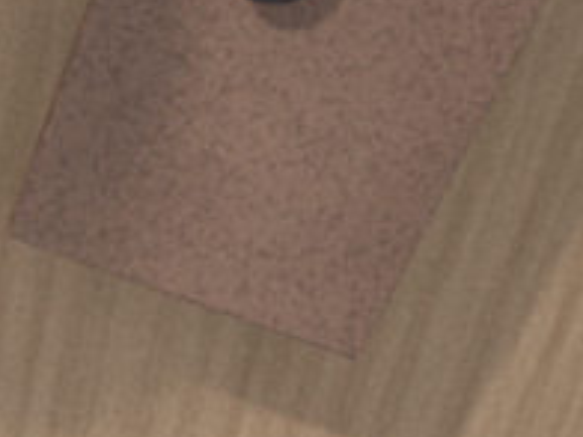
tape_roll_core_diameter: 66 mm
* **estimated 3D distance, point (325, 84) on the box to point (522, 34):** 42 mm.
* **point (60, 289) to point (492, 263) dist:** 112 mm.
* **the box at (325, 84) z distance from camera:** 207 mm.
